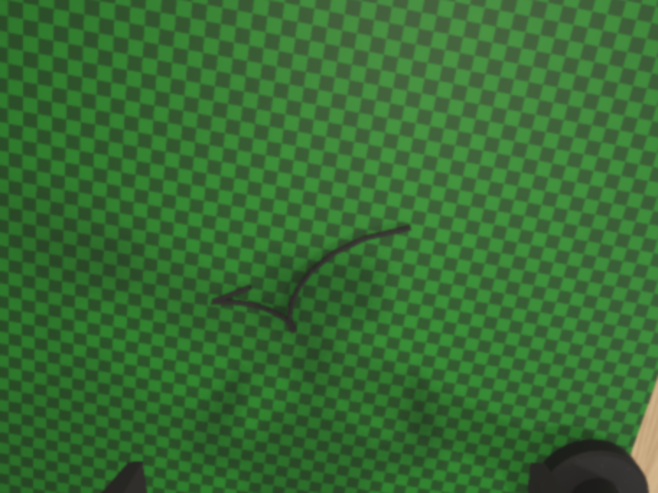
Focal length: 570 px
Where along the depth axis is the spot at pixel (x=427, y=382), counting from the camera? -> Roughly 455 millimetres from the viewpoint.
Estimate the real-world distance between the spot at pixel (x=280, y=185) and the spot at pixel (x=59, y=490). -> 335 millimetres or so.
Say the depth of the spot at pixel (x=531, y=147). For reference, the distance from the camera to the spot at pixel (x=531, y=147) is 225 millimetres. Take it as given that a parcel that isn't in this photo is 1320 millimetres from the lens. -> The camera is 225 millimetres from the spot at pixel (x=531, y=147).
